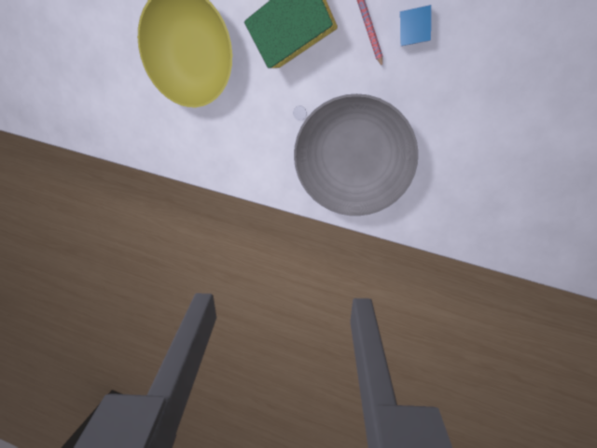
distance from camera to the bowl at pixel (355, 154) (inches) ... 16.5
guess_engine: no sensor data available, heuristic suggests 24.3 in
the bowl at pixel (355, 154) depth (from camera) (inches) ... 16.5
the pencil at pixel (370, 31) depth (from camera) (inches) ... 13.8
